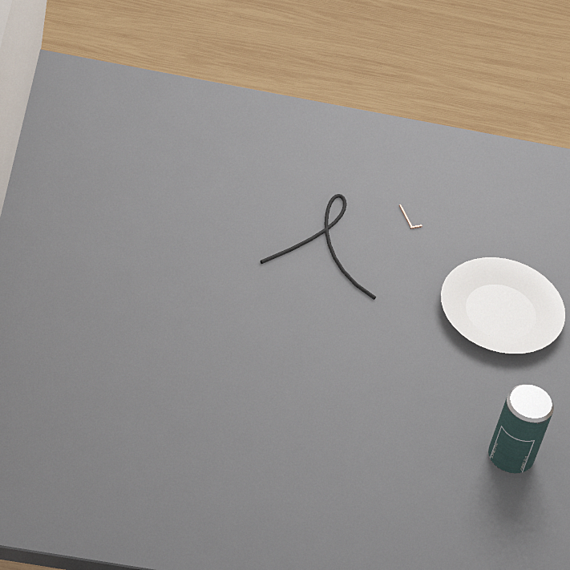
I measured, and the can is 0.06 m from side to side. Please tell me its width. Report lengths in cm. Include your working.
Real size ~ 6.0 cm (as stated)
So the width is 6.0 cm.
